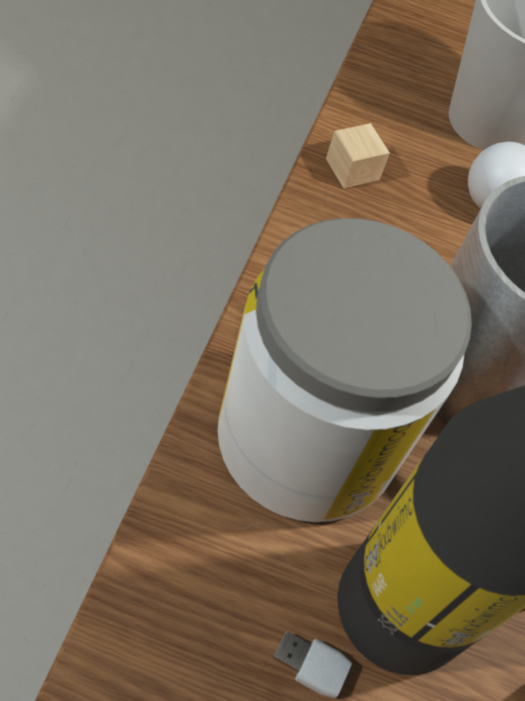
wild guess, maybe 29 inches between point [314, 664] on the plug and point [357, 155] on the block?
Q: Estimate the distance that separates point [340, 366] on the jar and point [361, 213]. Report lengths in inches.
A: About 8.6 inches
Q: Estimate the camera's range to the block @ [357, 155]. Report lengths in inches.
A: About 20 inches
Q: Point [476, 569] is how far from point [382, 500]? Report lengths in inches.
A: About 5.8 inches
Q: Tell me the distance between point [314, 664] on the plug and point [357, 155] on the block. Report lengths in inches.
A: About 10.9 inches
